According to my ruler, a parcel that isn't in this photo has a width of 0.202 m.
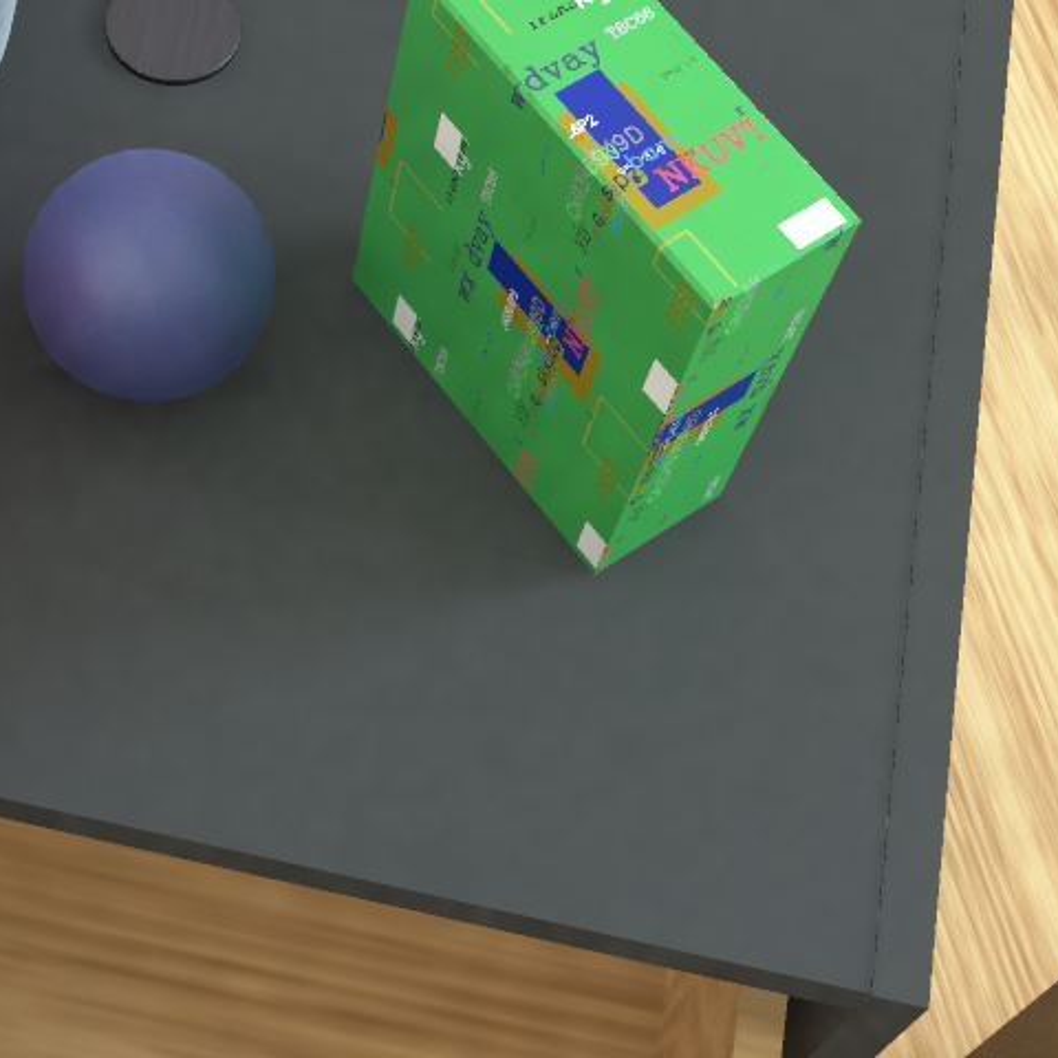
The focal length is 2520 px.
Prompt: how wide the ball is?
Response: 0.041 m

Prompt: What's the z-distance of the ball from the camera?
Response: 0.403 m

